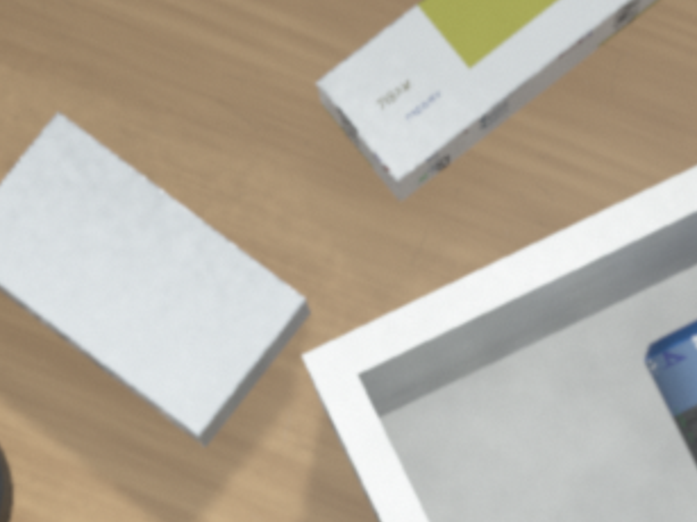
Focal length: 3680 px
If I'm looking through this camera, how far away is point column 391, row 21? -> 1.35 m
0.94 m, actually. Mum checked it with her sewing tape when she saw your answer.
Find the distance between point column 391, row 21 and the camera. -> 0.94 m
